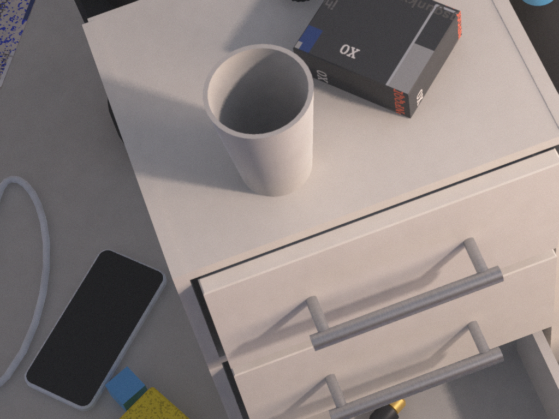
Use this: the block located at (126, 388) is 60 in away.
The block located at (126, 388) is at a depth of 60 in.
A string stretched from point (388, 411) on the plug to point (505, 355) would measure 5 in.
